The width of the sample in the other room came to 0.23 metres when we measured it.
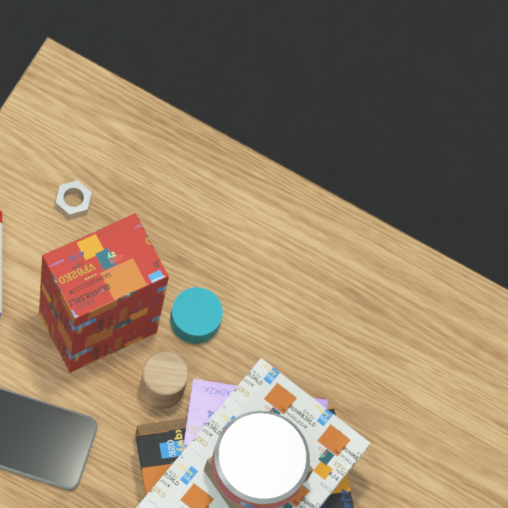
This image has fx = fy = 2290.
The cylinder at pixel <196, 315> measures 0.05 metres across.
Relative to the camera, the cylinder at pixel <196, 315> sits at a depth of 2.2 metres.
